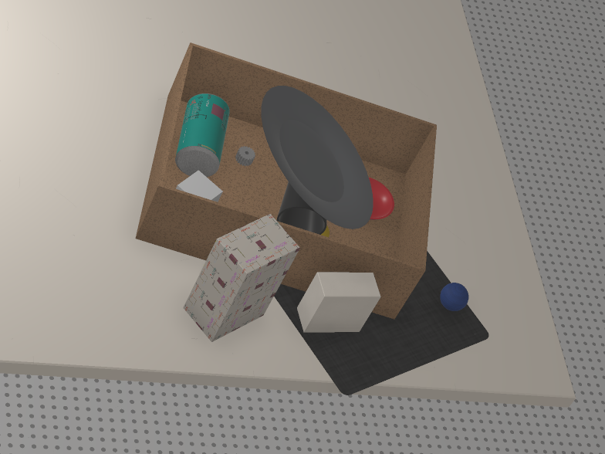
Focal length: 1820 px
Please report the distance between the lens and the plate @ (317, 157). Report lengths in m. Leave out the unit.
2.68
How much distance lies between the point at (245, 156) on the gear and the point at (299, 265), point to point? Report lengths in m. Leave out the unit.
0.23
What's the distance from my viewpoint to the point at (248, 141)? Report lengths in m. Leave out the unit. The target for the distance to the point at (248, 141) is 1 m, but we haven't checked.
2.8
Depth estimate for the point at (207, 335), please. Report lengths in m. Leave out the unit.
2.54
